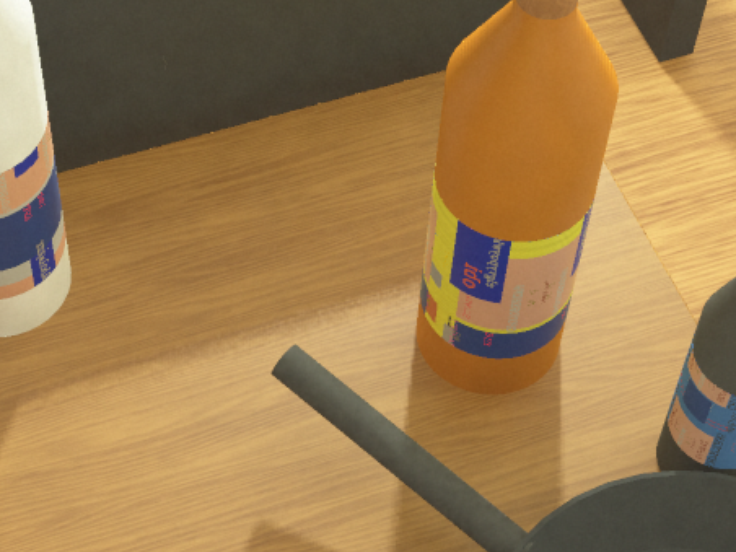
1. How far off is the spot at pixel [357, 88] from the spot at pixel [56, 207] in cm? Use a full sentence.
The direct distance between the spot at pixel [56, 207] and the spot at pixel [357, 88] works out to 29.4 centimeters.
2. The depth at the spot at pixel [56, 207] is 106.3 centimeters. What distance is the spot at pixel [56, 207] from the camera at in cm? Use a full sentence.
The spot at pixel [56, 207] sits 106.3 centimeters from the camera.
